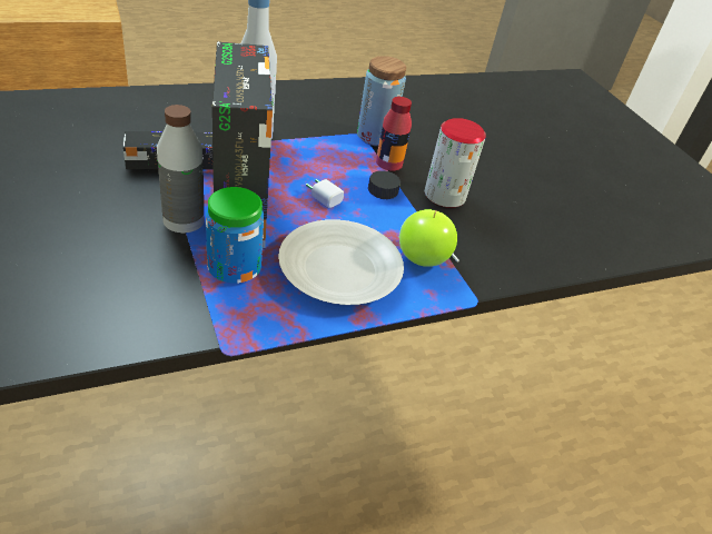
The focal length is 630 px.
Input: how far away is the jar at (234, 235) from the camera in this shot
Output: 72.7 cm
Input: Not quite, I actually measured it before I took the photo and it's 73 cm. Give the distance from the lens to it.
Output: 73 cm
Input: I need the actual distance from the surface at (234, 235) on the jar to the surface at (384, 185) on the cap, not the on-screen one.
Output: 30.6 cm
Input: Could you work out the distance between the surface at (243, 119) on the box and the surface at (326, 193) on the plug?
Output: 23.1 cm
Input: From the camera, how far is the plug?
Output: 91.8 cm
